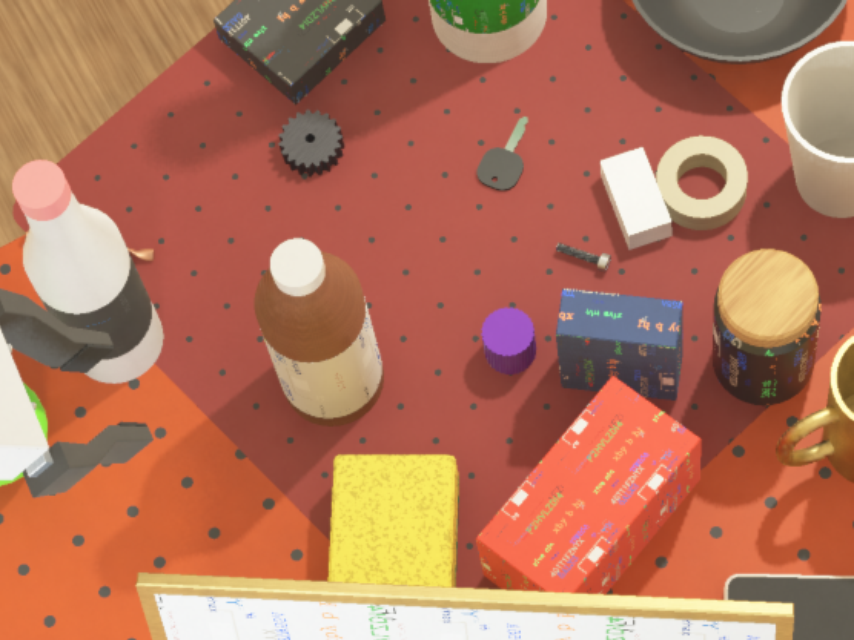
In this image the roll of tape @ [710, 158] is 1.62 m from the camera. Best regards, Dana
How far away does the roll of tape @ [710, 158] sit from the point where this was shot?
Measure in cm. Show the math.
Depth = 162.0 cm, as given
Answer: 162.0 cm
